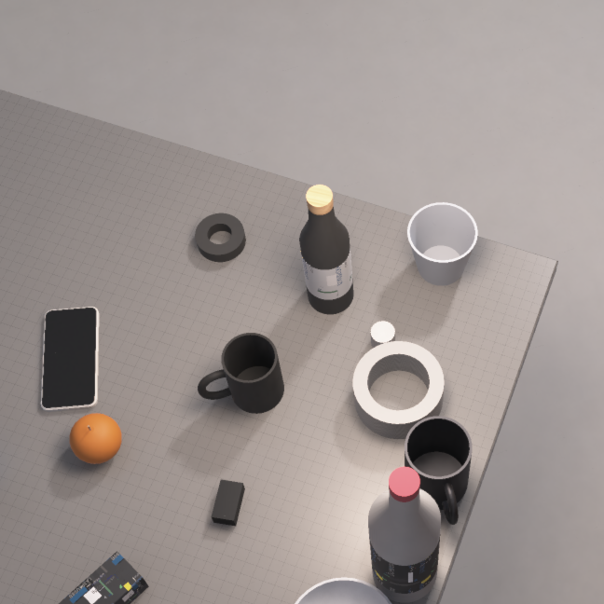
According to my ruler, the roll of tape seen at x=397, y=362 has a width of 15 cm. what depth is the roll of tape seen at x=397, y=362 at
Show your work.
Actual span ~ 15.0 cm (as stated)
Endpoints: (353, 390), (443, 390)
Apparent span = 443 - 353 = 90 px
Focal length ~ 1230 px
Distance = focal length * actual span / apparent span = 1230 * 15.0 / 90 = 205.0 cm
